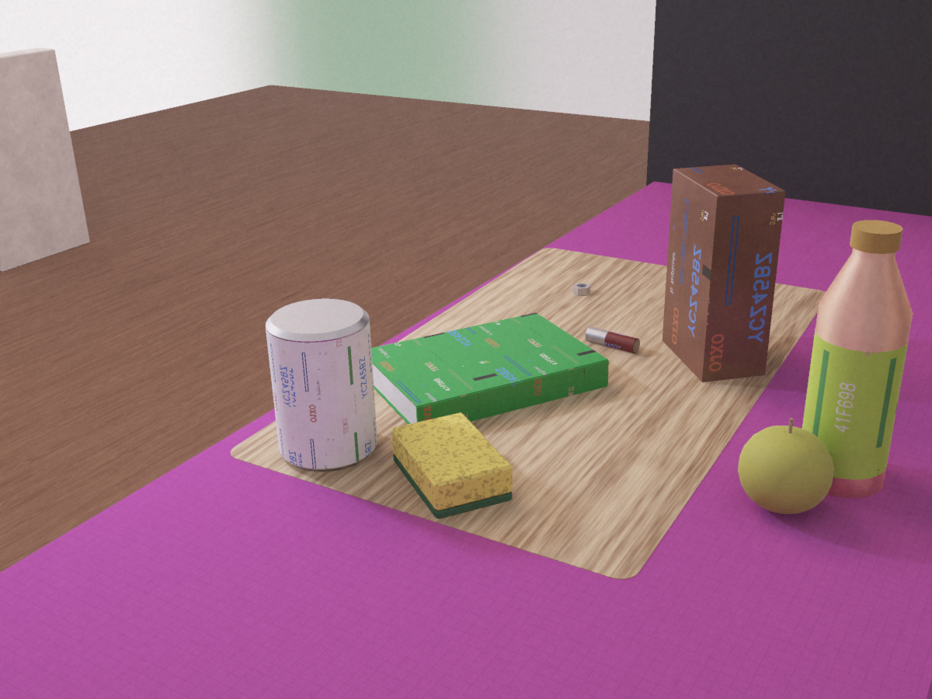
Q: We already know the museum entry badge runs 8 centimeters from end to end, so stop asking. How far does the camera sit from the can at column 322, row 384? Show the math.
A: True span: about 12.6 cm
Endpoints: (315, 299), (327, 471)
Span in the image = sqrt((327 - 315)^2 + (471 - 299)^2) = 172 px
Focal length: about 1010 px
Distance from the camera = focal length * true span / span in the image = 1010 * 12.6 / 172 = 74.0 cm
